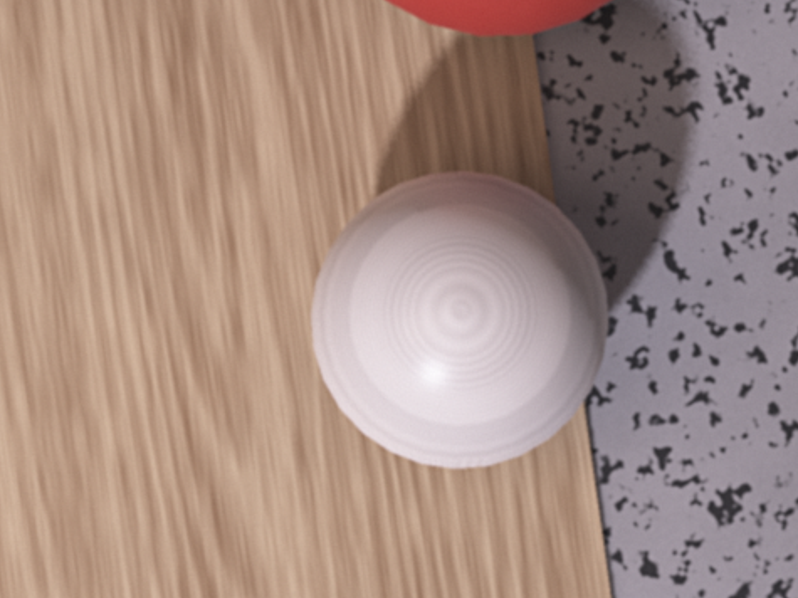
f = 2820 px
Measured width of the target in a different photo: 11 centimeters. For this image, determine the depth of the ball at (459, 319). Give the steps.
Real span ≈ 5.5 cm
Opposite edges: (355, 424), (564, 215)
Apparent span = √((564 - 355)² + (424 - 215)²) = 296 px
Depth = focal length · real span / apparent span = 2820 · 5.5 / 296 = 52.4 cm
